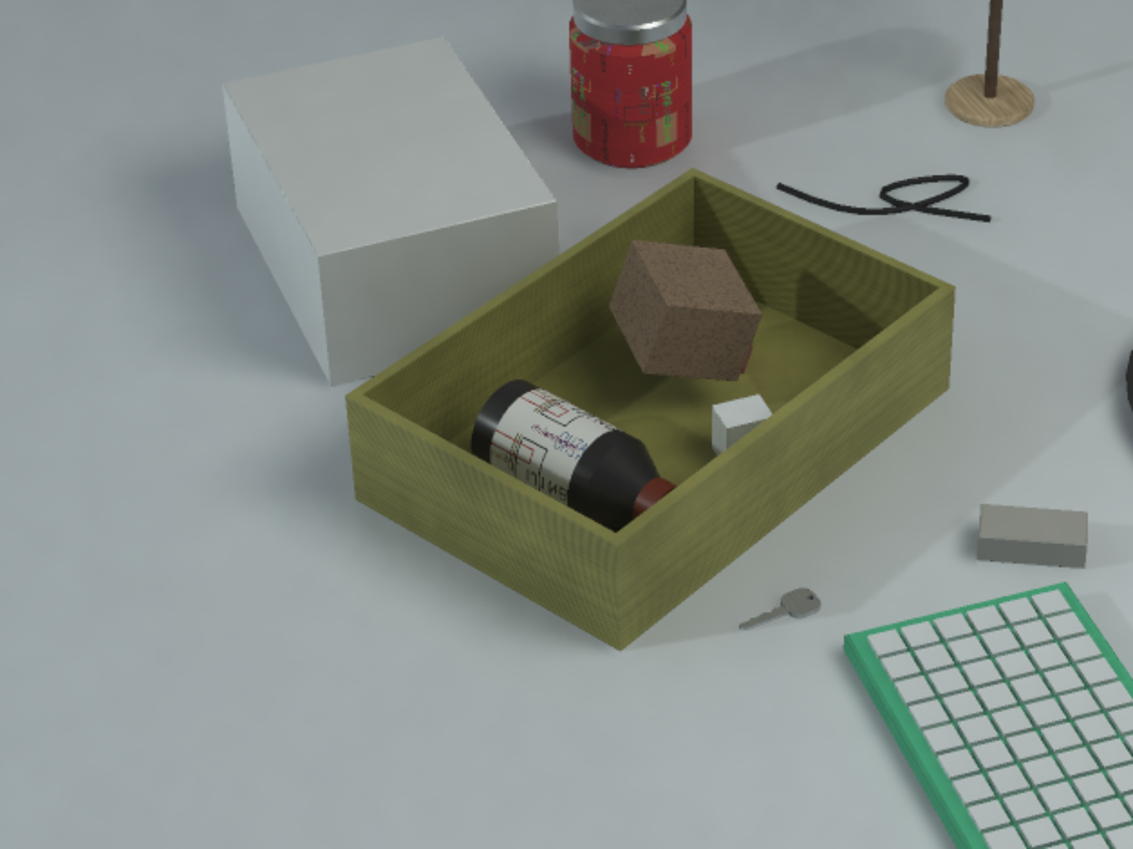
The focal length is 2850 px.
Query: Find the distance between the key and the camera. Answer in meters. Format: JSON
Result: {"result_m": 1.55}
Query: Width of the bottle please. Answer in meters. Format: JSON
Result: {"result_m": 0.05}
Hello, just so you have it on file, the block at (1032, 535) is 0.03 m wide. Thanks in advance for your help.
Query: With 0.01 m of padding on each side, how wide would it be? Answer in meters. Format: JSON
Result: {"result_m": 0.05}
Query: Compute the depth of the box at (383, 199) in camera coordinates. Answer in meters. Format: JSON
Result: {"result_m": 1.6}
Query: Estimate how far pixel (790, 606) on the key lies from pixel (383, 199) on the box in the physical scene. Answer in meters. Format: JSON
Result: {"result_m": 0.34}
